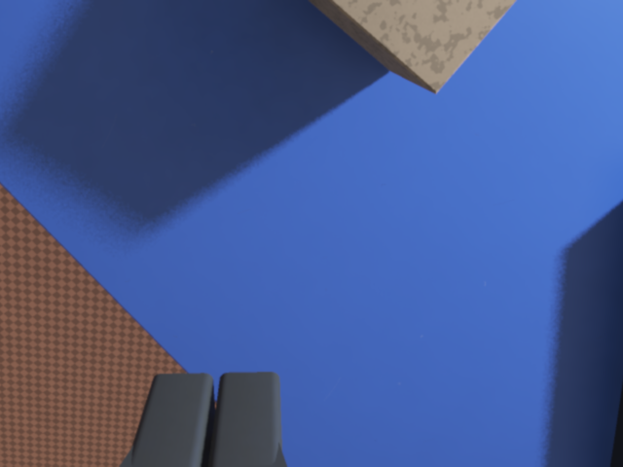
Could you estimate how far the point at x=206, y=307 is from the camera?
11.4 in

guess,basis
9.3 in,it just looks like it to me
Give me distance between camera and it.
11.4 in

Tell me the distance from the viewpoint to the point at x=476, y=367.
12.7 in

